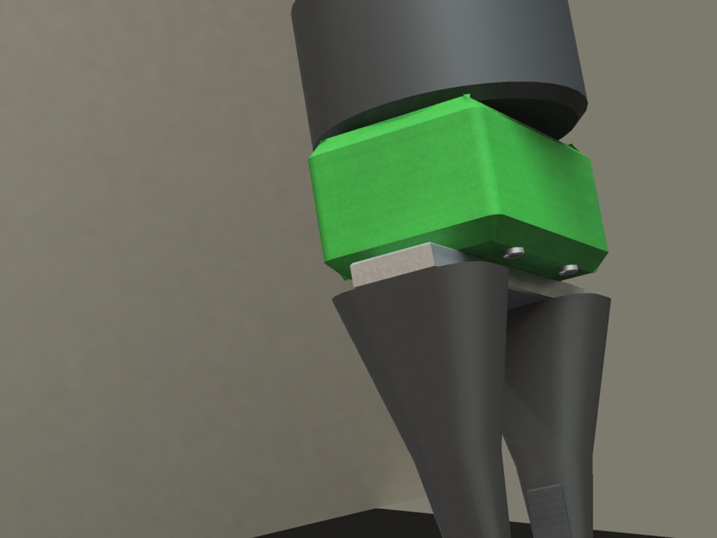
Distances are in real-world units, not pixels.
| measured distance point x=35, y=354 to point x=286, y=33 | 125.3 cm |
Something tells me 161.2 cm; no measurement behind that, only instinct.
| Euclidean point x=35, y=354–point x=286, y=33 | 125.3 cm |
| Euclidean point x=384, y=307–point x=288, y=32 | 470.2 cm |
